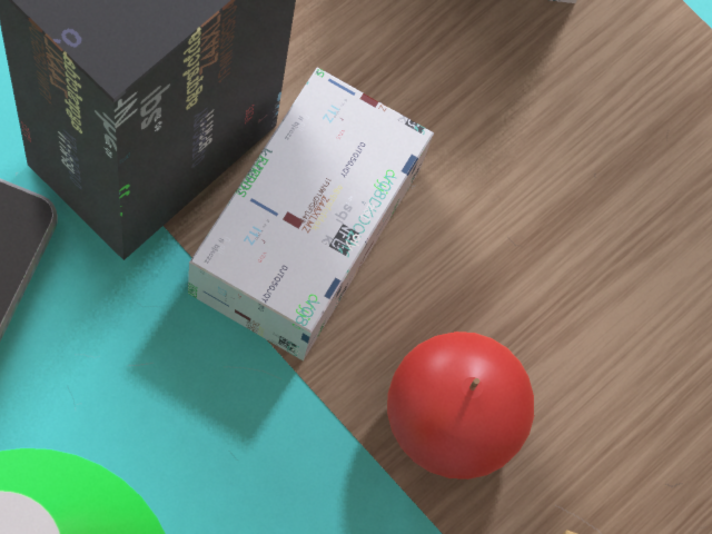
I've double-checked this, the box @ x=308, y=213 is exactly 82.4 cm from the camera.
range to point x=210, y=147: 82.7 cm.
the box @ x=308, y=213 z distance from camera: 82.4 cm.
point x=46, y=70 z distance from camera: 71.8 cm.
